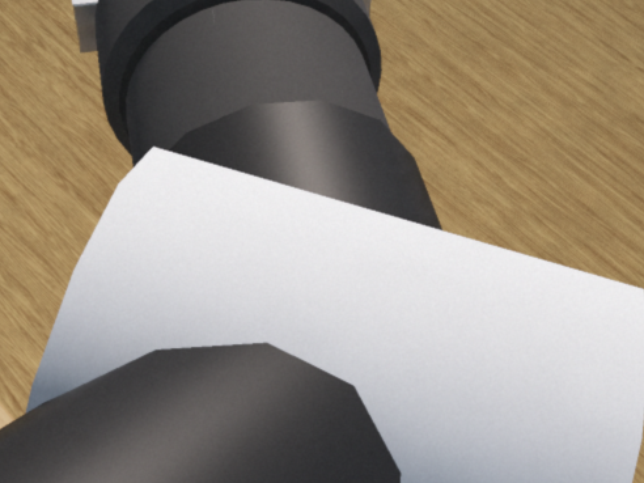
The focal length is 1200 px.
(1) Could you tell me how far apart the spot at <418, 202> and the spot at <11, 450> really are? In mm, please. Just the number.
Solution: 127
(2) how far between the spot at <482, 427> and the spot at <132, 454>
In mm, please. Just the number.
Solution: 66
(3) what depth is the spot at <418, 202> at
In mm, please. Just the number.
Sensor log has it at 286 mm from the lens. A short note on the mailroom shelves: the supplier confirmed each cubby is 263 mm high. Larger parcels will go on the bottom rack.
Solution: 286
